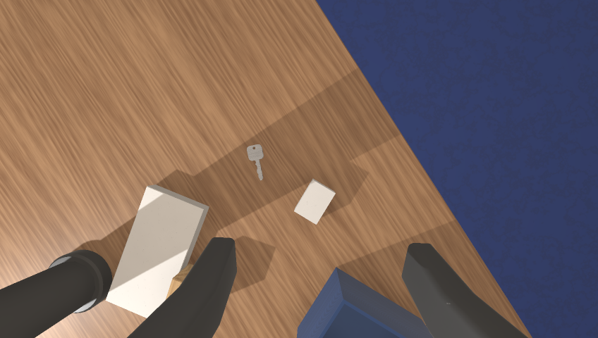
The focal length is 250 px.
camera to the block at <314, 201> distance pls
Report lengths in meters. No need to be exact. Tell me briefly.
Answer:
Estimated at 0.34 m.
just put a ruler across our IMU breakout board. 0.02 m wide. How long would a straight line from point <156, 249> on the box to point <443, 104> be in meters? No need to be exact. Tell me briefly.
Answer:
1.28 m or so.
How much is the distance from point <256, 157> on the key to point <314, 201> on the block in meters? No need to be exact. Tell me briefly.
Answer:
~0.11 m
